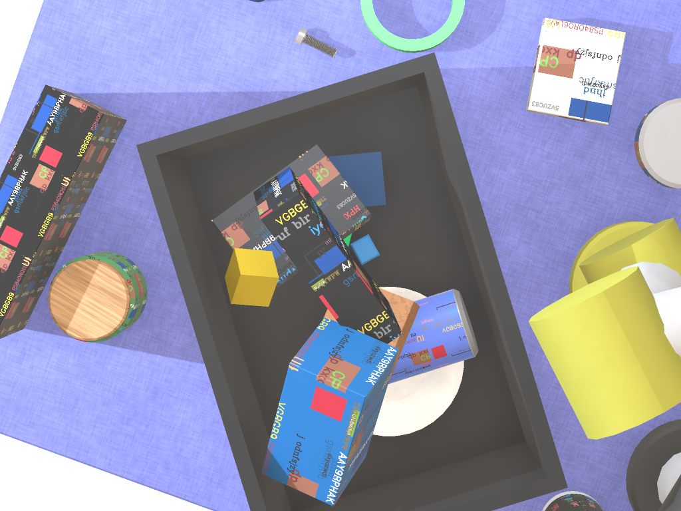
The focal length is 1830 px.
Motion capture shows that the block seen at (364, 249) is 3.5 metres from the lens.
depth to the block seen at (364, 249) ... 3.5 metres
